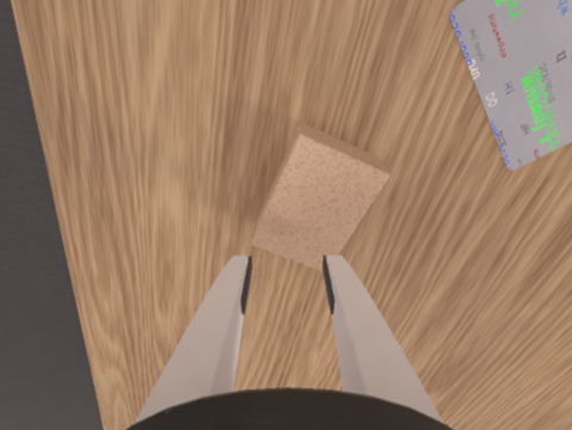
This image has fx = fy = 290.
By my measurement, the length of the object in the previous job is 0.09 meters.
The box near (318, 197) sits 0.14 meters from the camera.
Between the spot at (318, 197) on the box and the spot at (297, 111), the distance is 0.05 meters.
